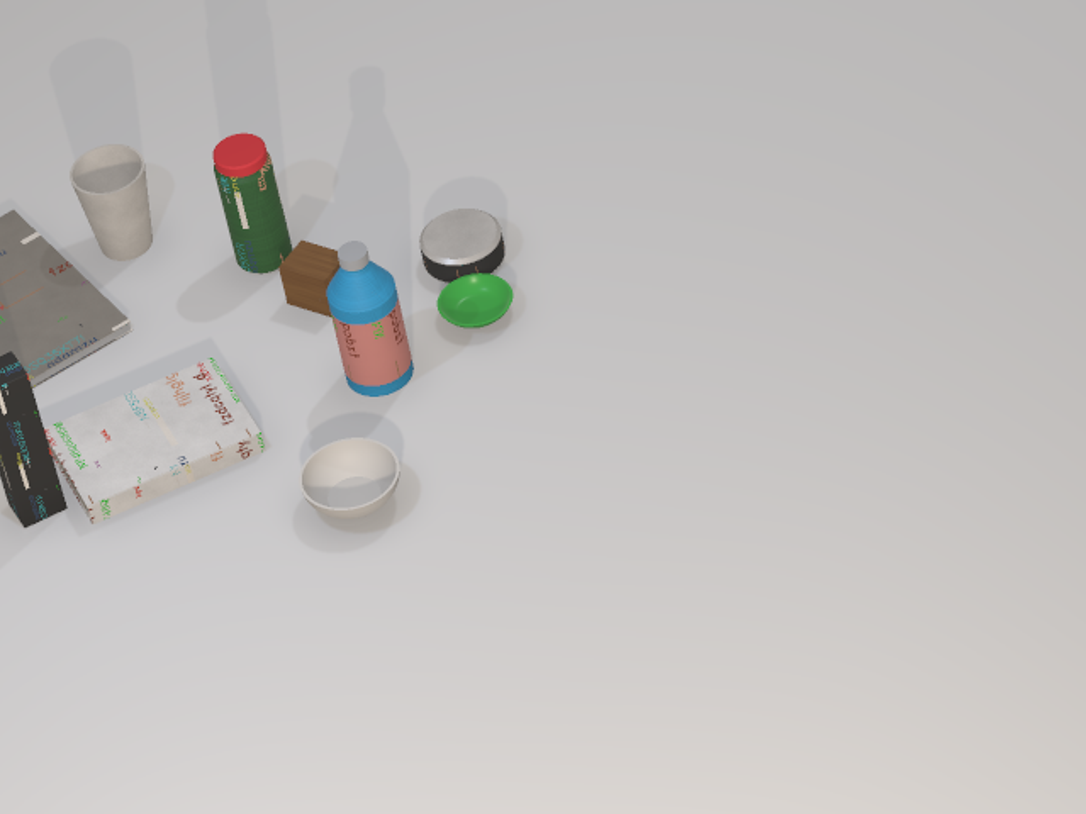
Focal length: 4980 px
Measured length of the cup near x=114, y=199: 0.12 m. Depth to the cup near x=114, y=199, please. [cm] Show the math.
True size ~ 12.0 cm (from the question)
Endpoints: (104, 146), (117, 259)
Apparent size = sqrt((117 - 104)**2 + (259 - 146)**2) = 114 px
Distance = focal length * true size / apparent size = 4980 * 12.0 / 114 = 524.2 cm
